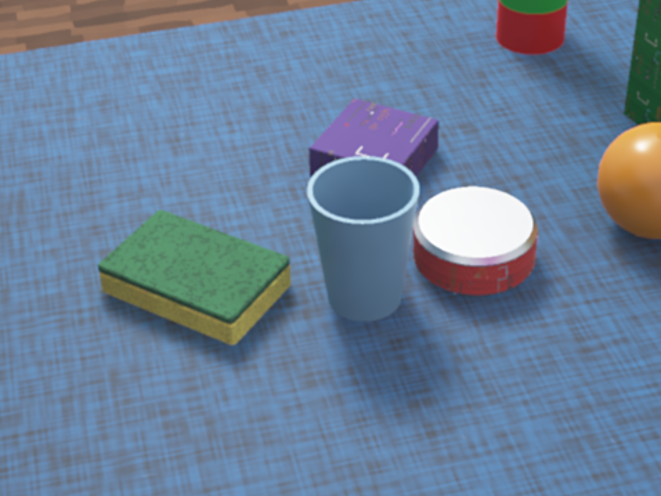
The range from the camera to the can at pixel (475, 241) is 87.8 cm.
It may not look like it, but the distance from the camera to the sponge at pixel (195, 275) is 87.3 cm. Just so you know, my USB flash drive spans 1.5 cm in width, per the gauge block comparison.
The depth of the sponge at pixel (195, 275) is 87.3 cm.
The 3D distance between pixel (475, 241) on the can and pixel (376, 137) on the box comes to 14.9 cm.
